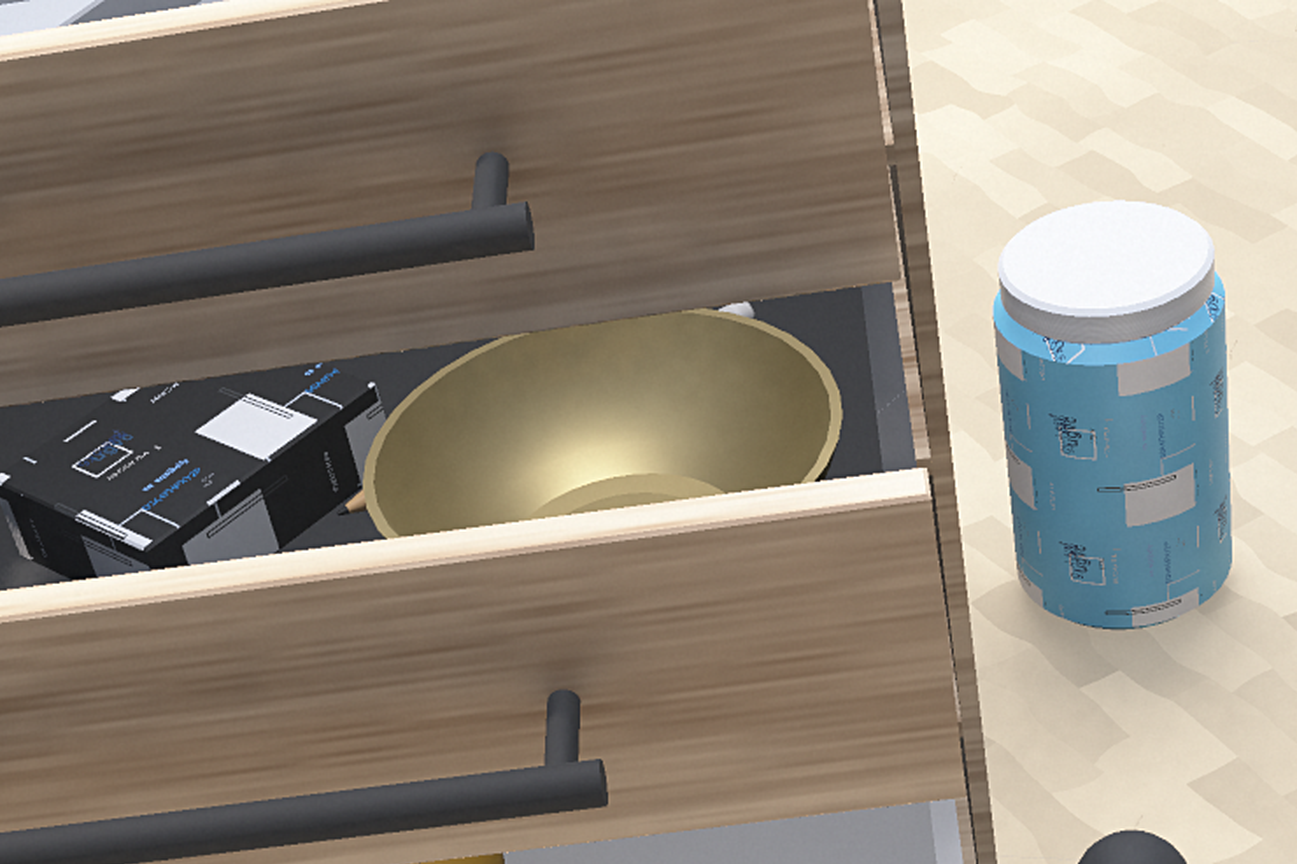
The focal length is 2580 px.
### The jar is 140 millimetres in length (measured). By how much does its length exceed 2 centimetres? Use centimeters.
12

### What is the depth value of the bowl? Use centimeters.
65.8

